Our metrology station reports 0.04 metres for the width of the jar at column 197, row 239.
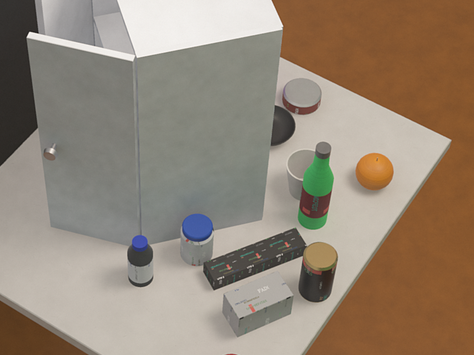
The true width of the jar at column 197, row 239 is 0.04 metres.
